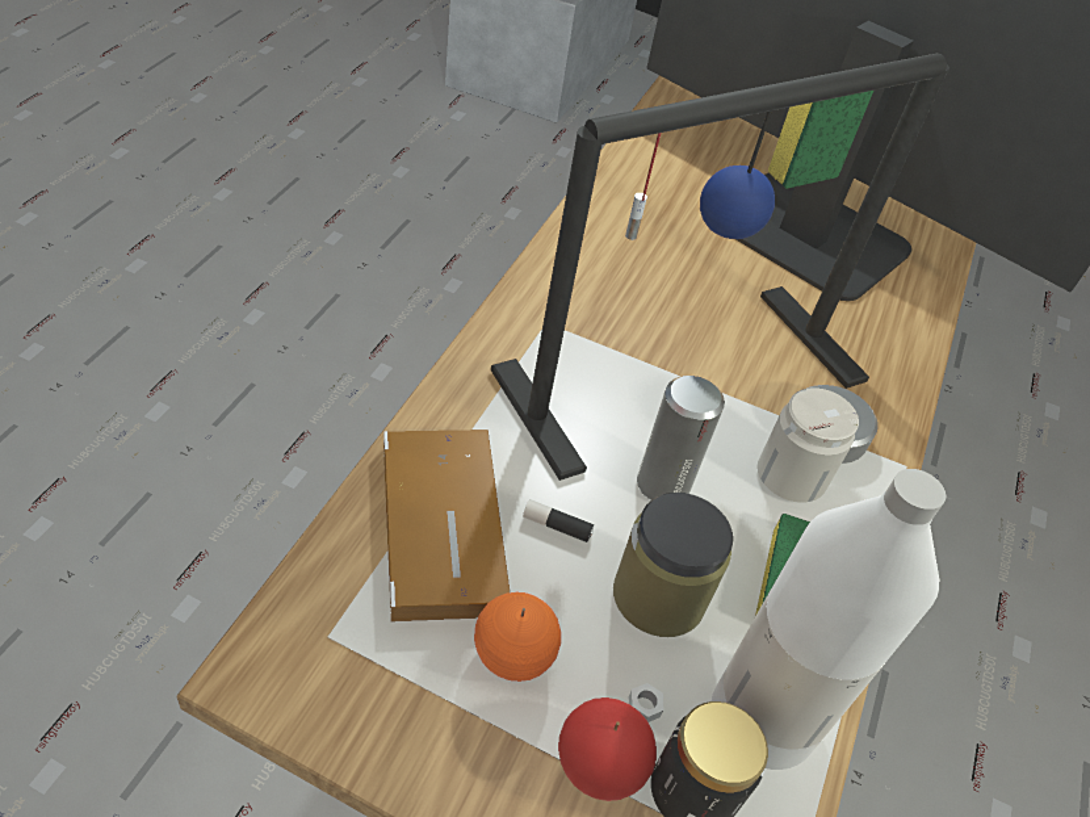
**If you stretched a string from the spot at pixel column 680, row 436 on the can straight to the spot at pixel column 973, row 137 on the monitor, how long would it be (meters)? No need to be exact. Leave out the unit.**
0.5

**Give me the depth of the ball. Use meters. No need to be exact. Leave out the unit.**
0.87

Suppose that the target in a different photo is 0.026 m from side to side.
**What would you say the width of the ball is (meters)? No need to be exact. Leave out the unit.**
0.06

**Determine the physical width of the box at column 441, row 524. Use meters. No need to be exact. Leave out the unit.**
0.1

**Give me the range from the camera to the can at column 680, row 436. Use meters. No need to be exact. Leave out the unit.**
0.87

